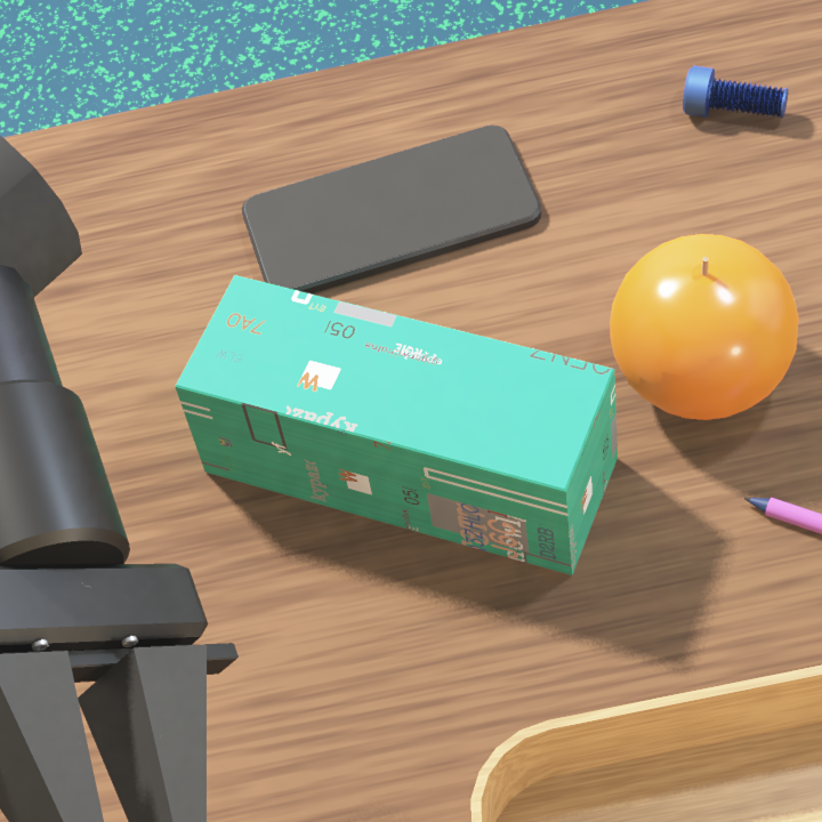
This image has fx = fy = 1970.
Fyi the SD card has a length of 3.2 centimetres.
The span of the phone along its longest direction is 14.1 centimetres.
